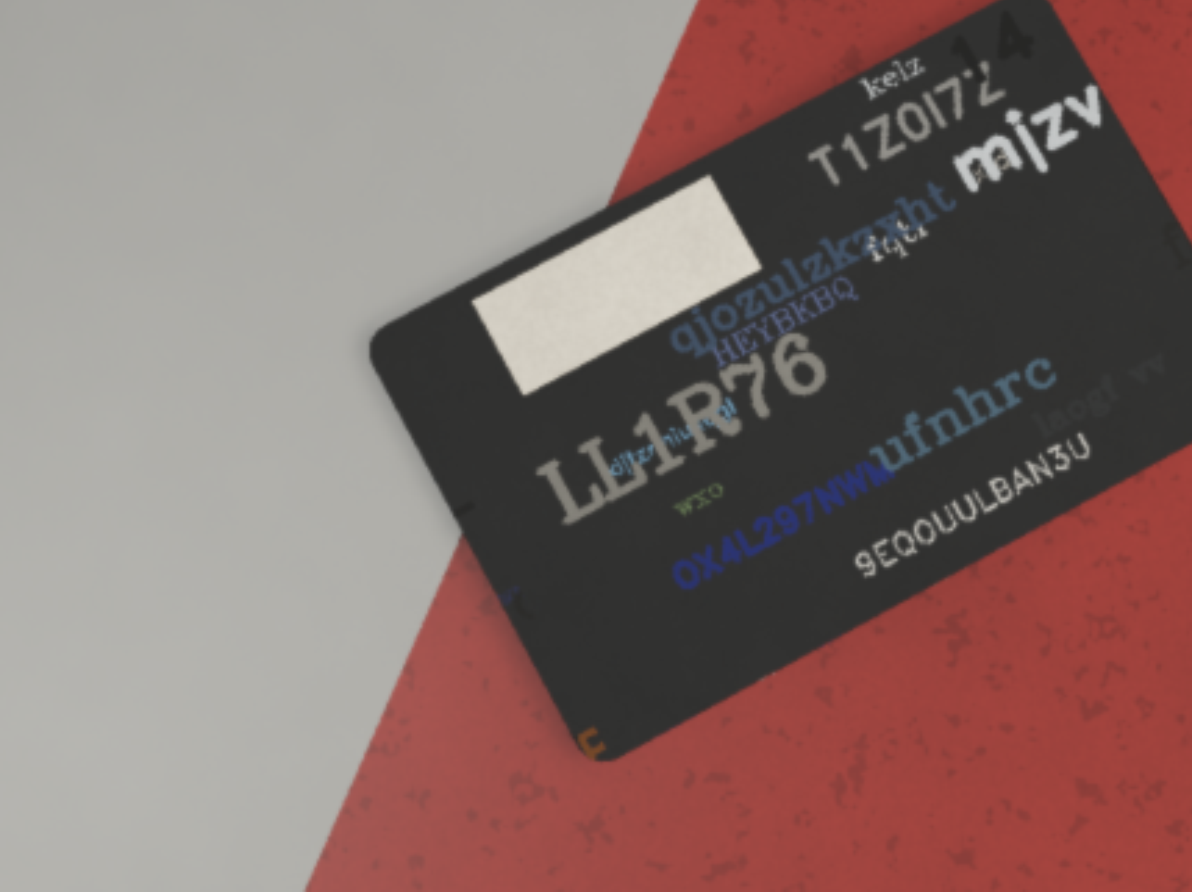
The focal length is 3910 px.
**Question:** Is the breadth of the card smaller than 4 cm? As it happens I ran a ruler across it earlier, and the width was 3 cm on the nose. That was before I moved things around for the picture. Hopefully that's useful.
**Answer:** Yes.

